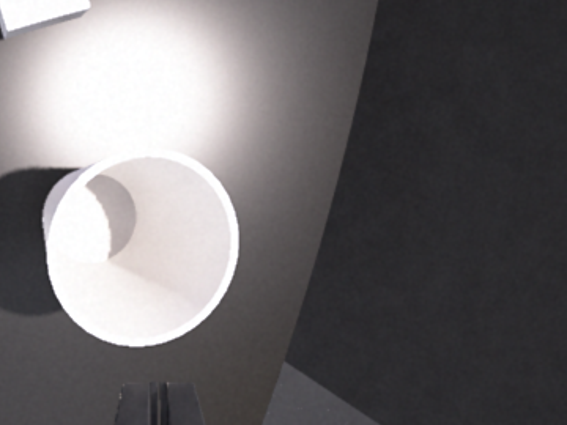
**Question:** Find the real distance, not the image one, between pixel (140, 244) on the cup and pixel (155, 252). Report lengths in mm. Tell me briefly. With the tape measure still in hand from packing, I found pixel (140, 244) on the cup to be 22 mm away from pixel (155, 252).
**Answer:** According to the information above, 22 mm.

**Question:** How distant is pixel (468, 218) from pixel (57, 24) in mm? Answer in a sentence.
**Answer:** I get 731 mm.

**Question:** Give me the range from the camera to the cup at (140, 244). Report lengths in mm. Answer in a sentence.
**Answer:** It's 357 mm away.

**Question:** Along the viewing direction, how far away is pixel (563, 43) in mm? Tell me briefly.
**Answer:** 780 mm from the camera.

